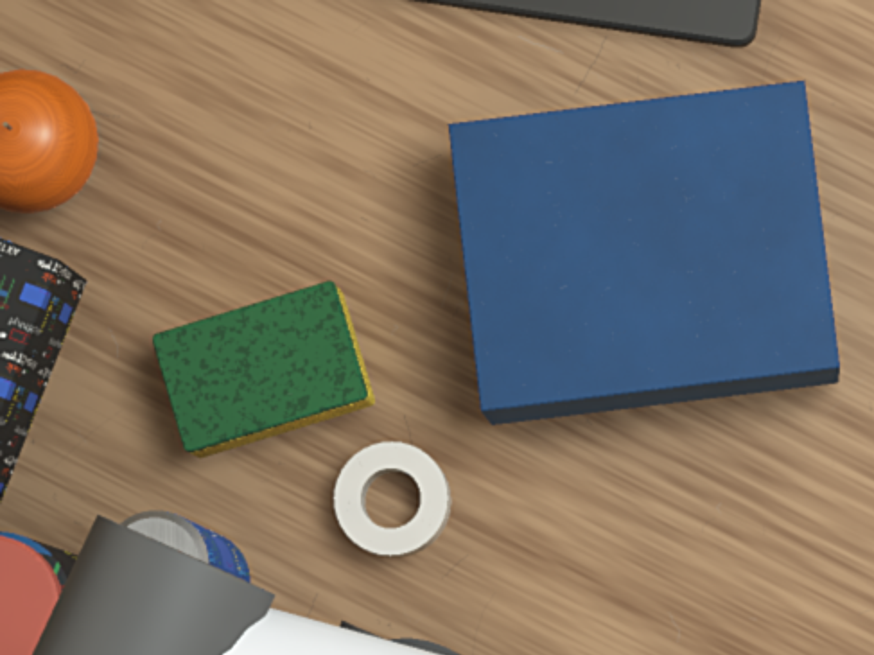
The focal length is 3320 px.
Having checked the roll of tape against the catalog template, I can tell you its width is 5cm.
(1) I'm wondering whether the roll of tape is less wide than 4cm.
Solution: No.
